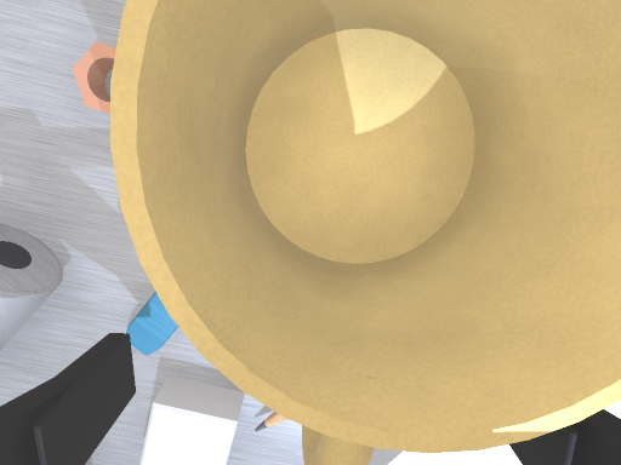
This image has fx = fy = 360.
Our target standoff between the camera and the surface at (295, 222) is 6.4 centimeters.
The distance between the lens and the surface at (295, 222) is 12.8 centimeters.
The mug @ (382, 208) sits 12.7 centimeters from the camera.
